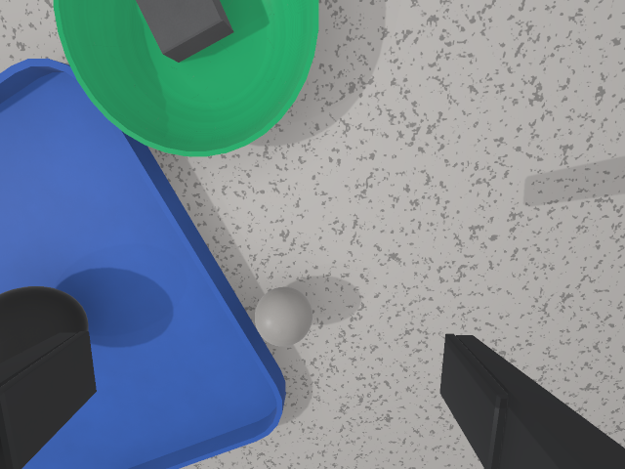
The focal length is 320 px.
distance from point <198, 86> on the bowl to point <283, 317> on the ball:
0.154 m
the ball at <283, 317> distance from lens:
0.205 m
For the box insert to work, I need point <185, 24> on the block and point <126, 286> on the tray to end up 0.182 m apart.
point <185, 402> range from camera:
0.271 m
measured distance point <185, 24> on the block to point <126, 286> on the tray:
0.183 m
